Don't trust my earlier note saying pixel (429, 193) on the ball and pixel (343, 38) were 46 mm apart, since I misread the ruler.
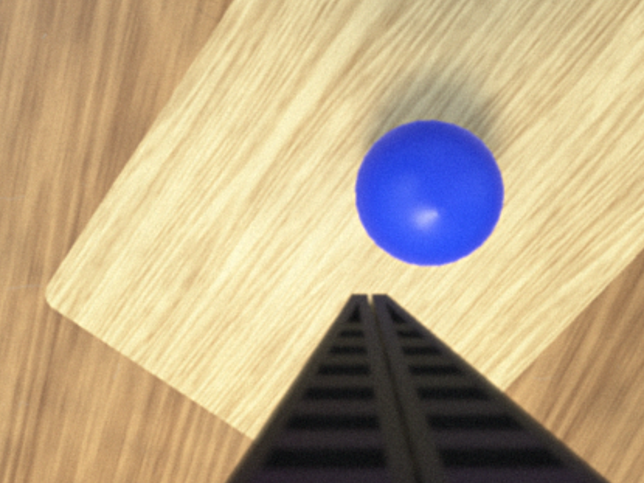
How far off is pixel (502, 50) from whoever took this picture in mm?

191

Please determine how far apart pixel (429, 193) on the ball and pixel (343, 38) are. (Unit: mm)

94

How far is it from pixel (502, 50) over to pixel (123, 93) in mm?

187

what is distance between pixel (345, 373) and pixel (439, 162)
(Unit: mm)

105

